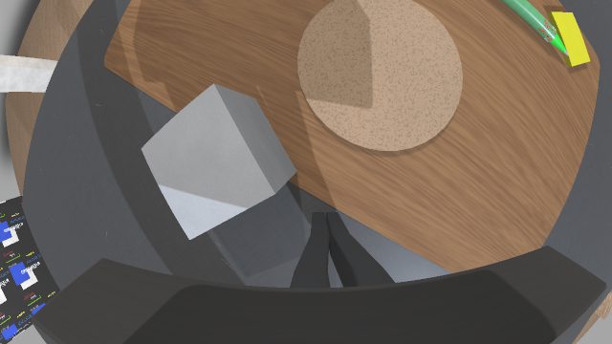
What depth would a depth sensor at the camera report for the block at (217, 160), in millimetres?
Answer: 90
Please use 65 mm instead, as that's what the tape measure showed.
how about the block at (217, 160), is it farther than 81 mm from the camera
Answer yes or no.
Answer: no
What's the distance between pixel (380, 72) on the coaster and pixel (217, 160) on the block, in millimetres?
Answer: 71
